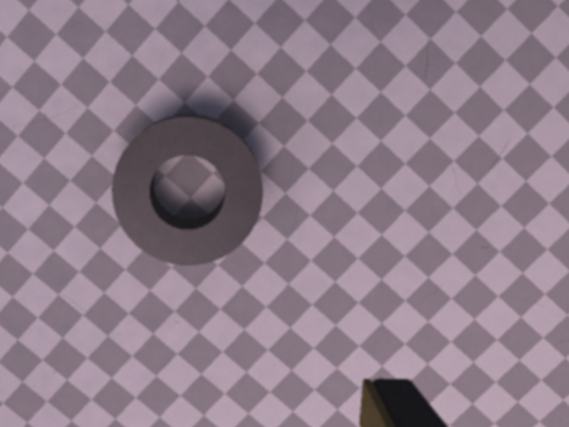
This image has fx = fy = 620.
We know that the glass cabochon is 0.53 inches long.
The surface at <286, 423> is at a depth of 12.1 inches.
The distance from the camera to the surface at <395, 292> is 11.7 inches.
